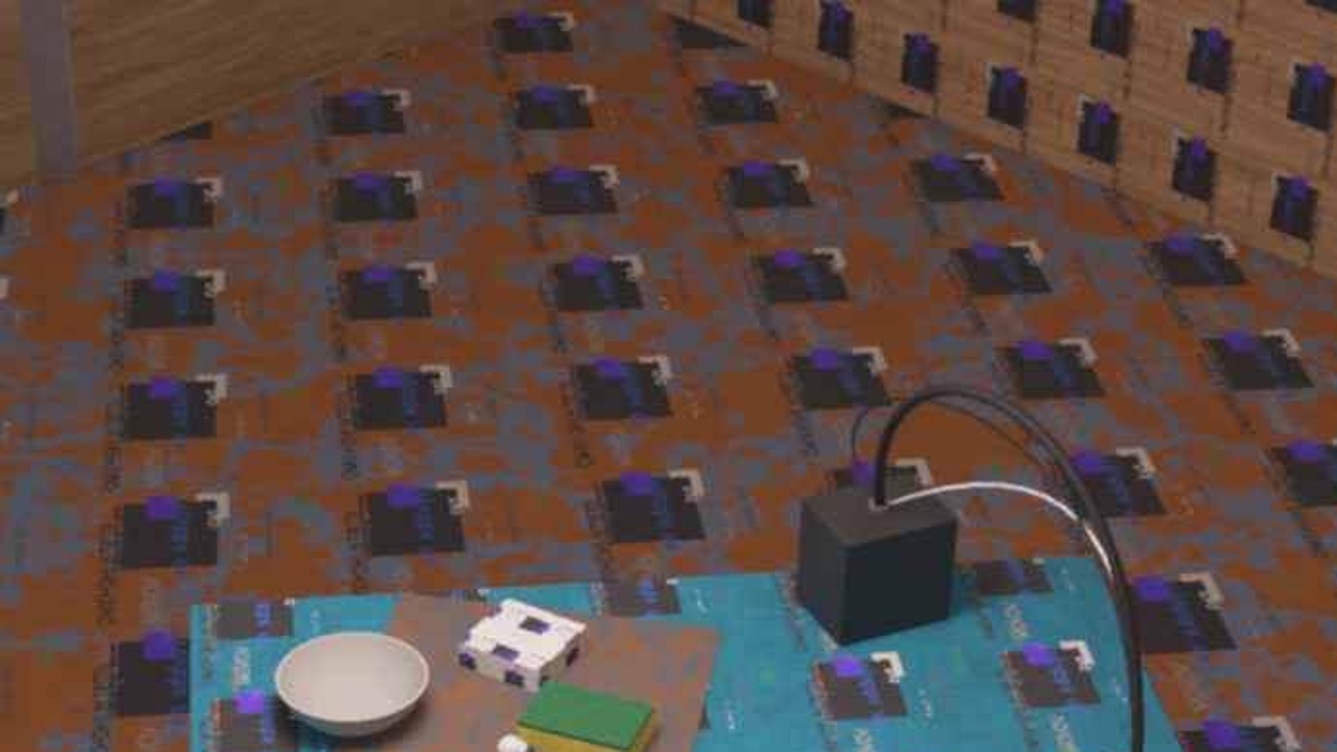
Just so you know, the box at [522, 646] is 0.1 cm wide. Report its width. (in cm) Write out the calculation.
0.1 cm can't be right, so I'll go by the picture.
Depth ≈ 262.5 cm
Opposite edges: (473, 628), (570, 663)
Apparent span = √((570 − 473)² + (663 − 628)²) = 103 px
Focal length ≈ 2860 px
Real span = depth × apparent span / focal length = 262.5 × 103 / 2860 = 9.5 cm
